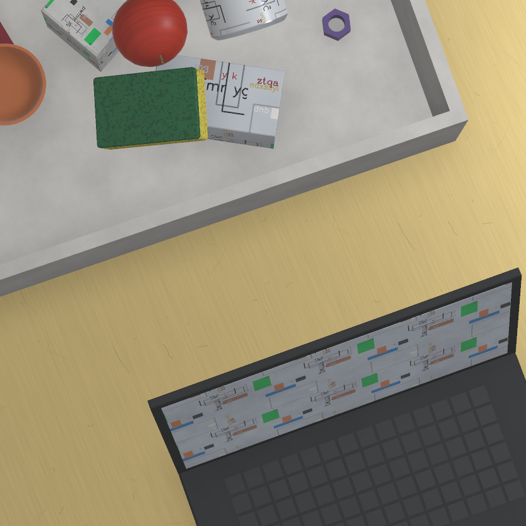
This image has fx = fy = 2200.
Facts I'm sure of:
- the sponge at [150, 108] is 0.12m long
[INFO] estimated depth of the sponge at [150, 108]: 2.31m.
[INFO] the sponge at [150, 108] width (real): 0.08m.
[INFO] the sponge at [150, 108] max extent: 0.12m.
